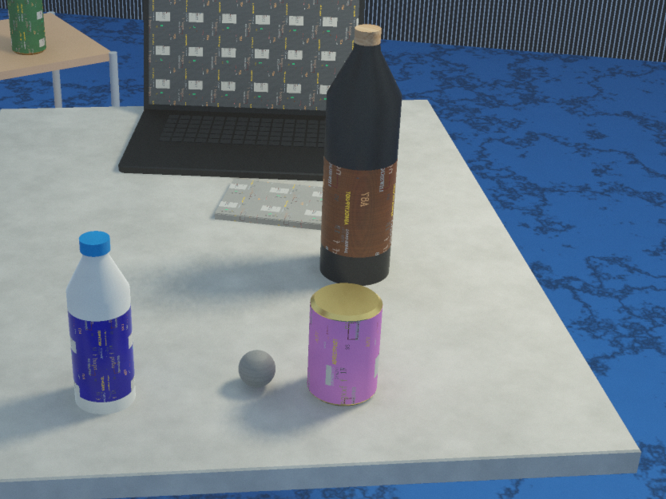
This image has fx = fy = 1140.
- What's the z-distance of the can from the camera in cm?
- ~114.7 cm
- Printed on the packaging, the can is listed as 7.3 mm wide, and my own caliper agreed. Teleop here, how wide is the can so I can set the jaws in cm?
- It looks closer to 7.3 cm, so I'd double-check that 7.3 mm.
